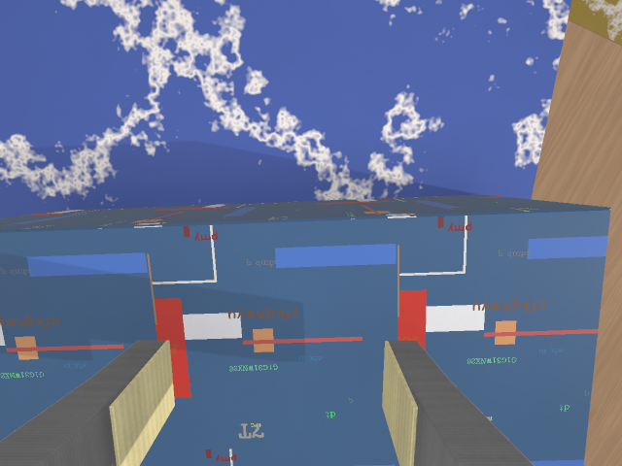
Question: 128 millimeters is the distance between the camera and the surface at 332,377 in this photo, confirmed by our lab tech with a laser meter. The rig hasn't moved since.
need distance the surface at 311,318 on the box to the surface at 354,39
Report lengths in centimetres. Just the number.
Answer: 16.5

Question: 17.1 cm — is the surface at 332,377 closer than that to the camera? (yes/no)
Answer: Yes.

